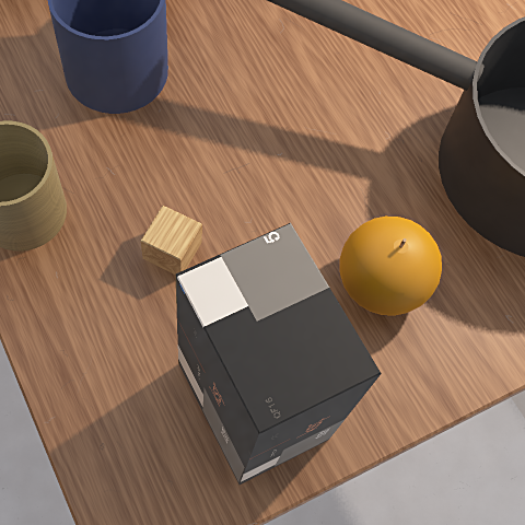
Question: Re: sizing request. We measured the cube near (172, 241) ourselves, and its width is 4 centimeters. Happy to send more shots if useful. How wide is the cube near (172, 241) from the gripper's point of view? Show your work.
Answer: Physical size: about 4.0 cm (given)
So the width is 4.0 cm.
